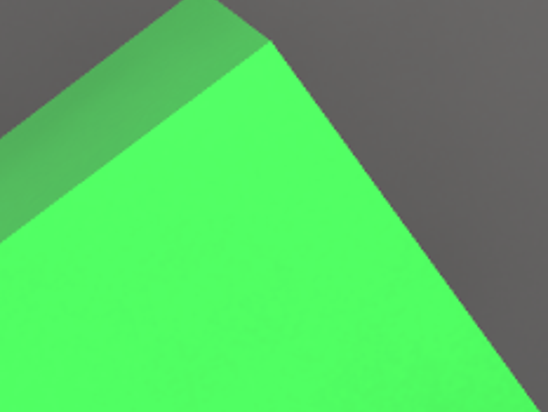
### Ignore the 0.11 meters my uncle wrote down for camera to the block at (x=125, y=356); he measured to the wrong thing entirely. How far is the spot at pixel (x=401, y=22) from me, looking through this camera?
0.13 meters.

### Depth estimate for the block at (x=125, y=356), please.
0.09 meters.

